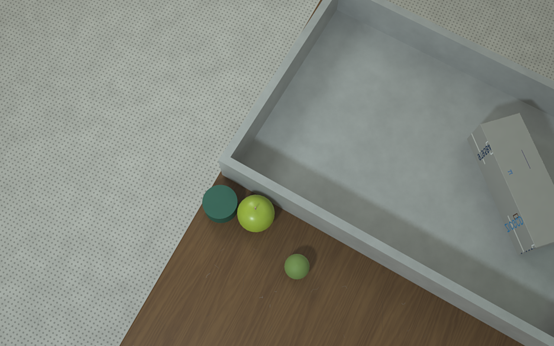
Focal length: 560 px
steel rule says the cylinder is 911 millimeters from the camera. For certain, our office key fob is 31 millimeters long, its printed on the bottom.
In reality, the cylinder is 57 millimeters wide.
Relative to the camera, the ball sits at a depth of 871 millimeters.
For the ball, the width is 38 millimeters.
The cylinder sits 911 millimeters from the camera.
